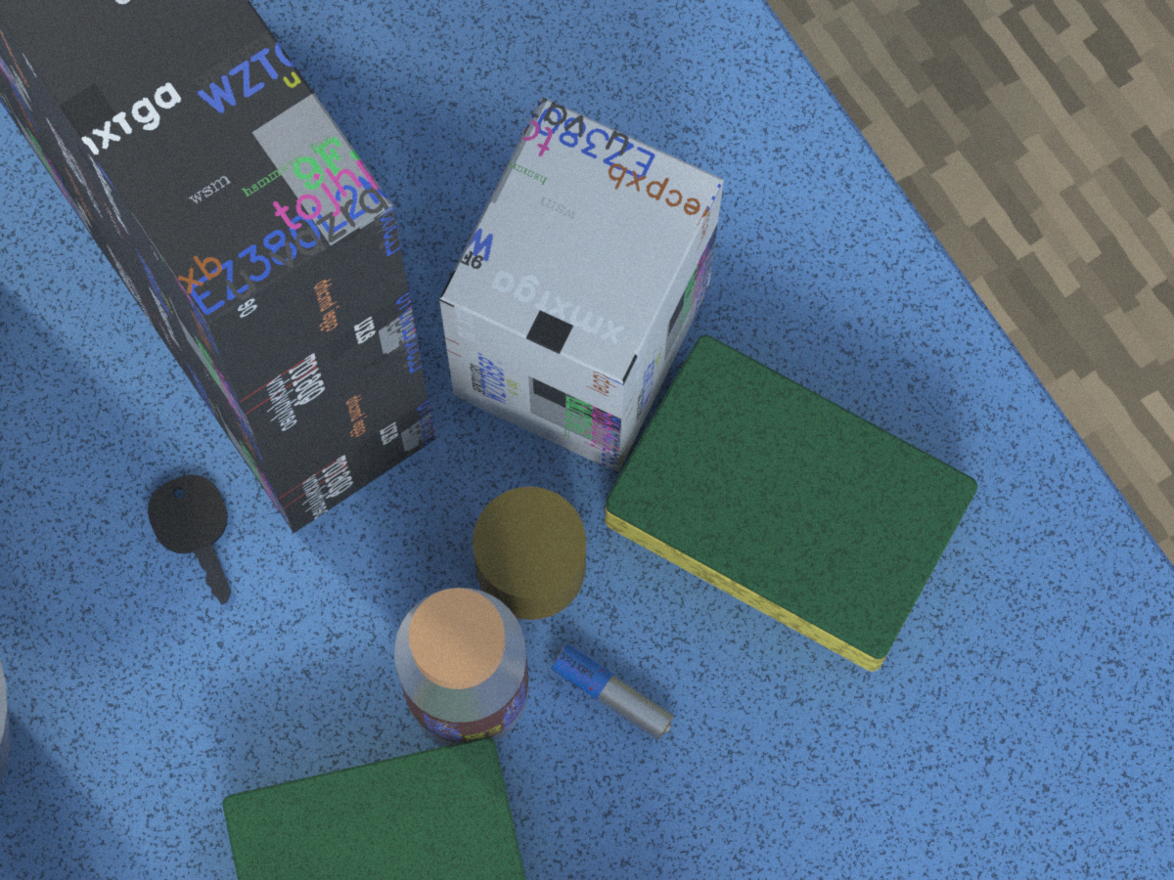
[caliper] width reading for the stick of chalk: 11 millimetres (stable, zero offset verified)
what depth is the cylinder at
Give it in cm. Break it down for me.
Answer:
Physical size ≈ 3.7 cm
Endpoints: (474, 553), (585, 553)
Size in the image = 585 − 474 = 111 px
Focal length ≈ 3360 px
Distance = focal length × physical size / size in the image = 3360 × 3.7 / 111 = 112.0 cm
